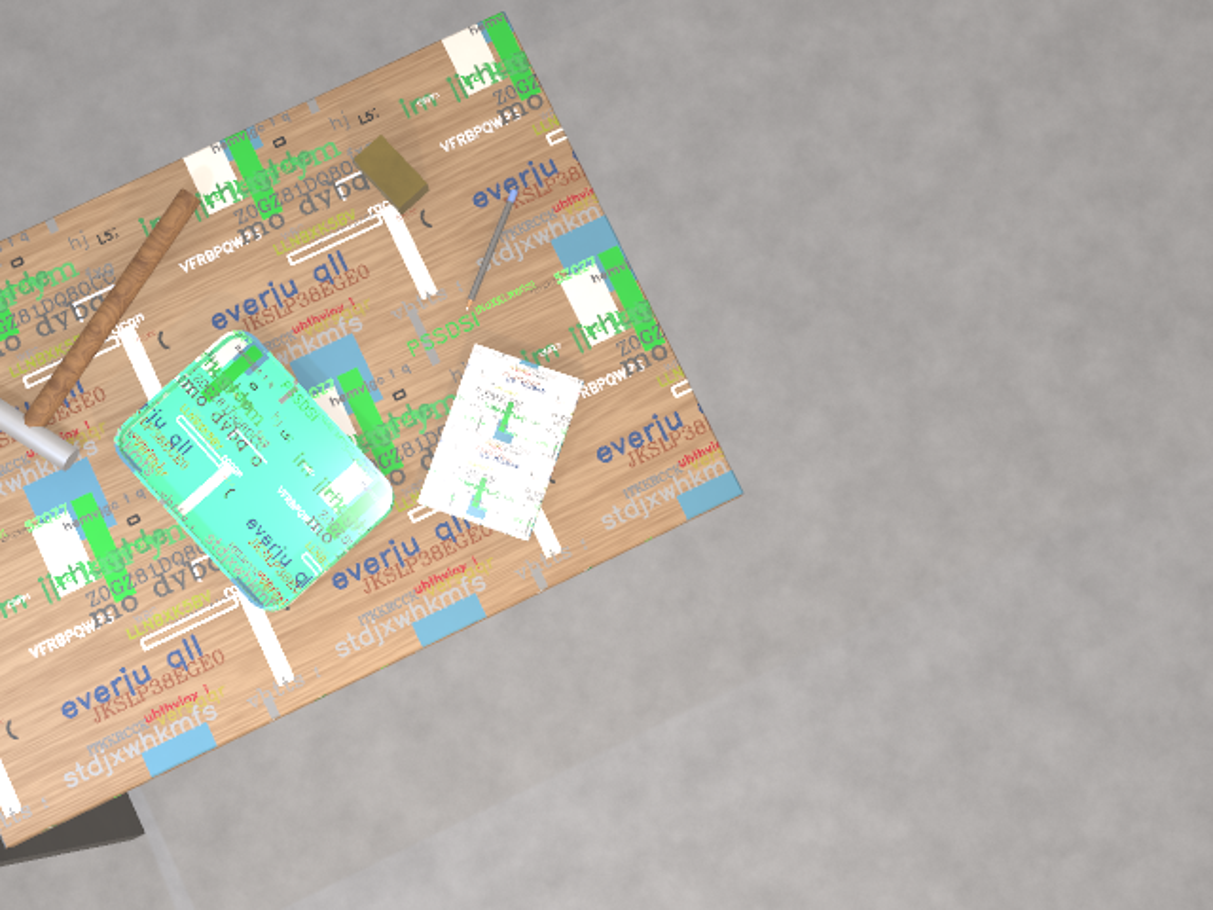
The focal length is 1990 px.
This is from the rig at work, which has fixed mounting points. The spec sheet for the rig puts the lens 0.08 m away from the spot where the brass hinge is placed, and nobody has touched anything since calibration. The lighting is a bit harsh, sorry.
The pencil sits 2.1 m from the camera.
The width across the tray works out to 0.26 m.
